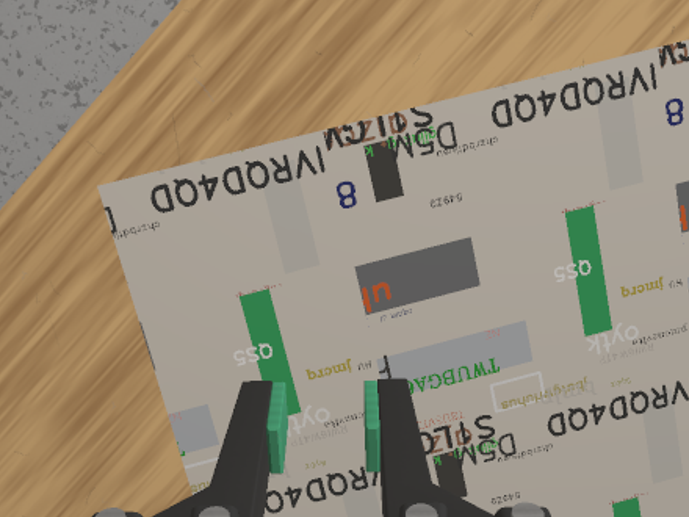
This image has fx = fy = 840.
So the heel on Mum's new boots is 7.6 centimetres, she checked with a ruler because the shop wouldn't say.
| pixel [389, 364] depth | 27.7 centimetres |
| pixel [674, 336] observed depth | 28.8 centimetres |
